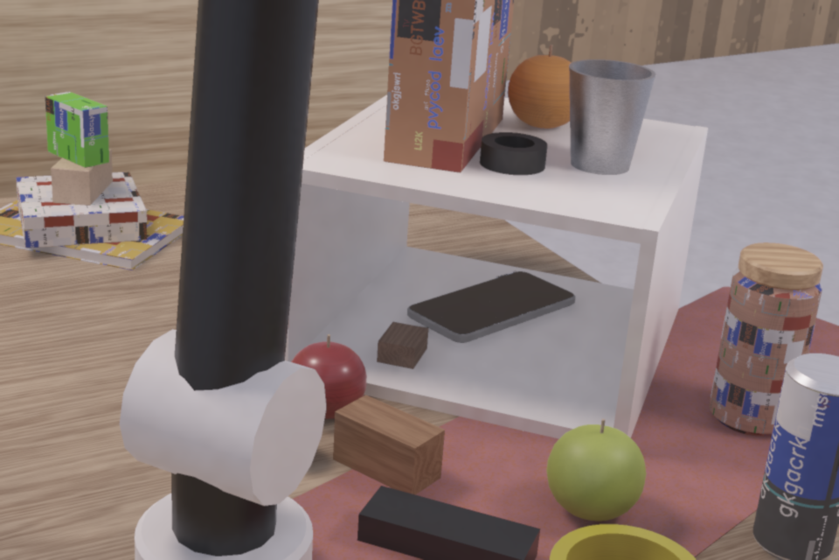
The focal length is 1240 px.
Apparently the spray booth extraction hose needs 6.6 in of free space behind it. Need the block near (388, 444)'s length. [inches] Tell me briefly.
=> 3.2 in.
